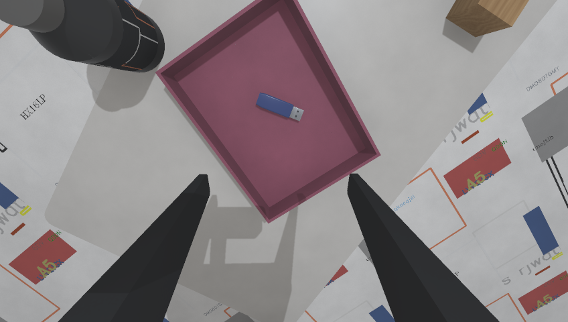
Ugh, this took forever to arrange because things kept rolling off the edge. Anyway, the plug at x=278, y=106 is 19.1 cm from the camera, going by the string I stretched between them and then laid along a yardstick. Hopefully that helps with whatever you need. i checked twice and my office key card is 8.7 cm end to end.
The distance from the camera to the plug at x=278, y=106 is 19.1 cm.
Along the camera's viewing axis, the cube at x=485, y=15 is 16.5 cm out.
